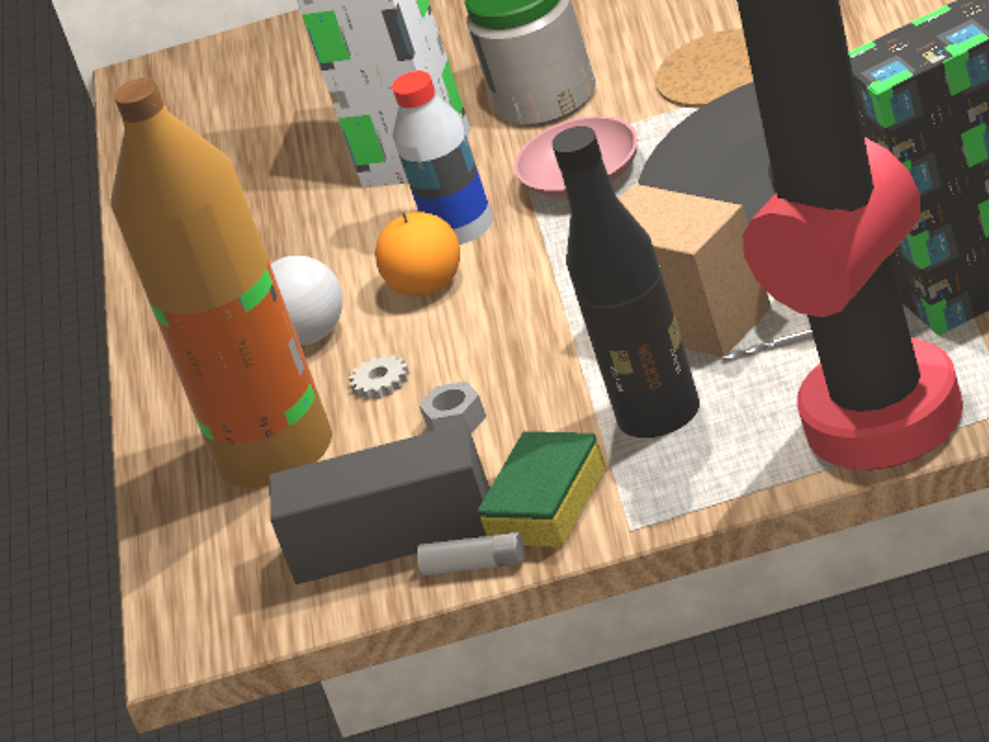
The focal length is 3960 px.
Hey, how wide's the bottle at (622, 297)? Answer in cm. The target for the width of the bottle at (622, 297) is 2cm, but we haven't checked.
approximately 6cm

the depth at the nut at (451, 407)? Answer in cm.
approximately 282cm

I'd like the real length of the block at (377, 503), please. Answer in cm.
approximately 15cm

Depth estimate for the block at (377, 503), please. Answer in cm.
approximately 267cm

